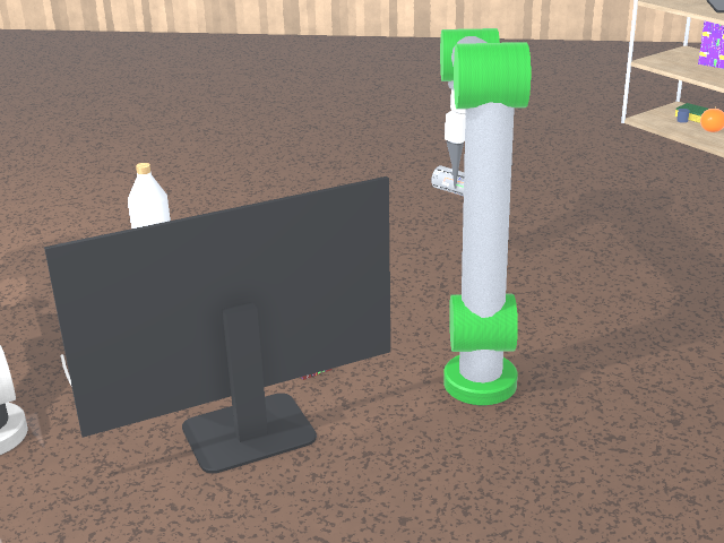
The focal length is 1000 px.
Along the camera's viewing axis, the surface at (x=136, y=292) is 5.4ft out.
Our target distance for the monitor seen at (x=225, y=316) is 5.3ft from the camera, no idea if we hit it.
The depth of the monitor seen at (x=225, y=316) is 5.6ft.
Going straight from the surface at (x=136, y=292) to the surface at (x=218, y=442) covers 1.2ft.
